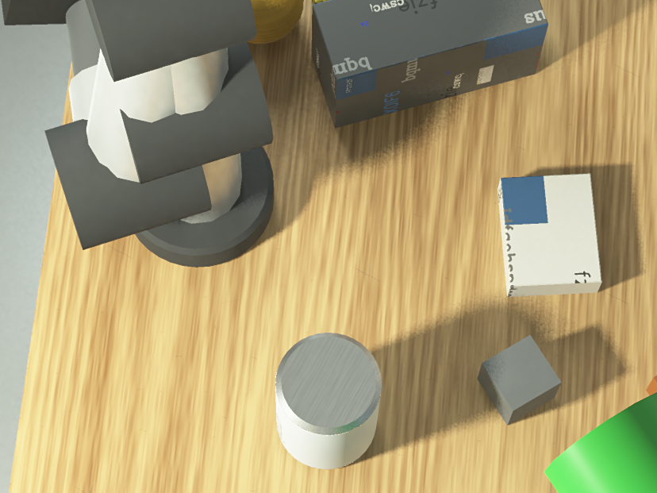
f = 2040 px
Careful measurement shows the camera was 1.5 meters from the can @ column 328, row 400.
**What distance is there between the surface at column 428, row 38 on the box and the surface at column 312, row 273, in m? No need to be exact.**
0.2 meters.

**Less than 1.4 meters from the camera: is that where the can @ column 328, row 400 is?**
No.

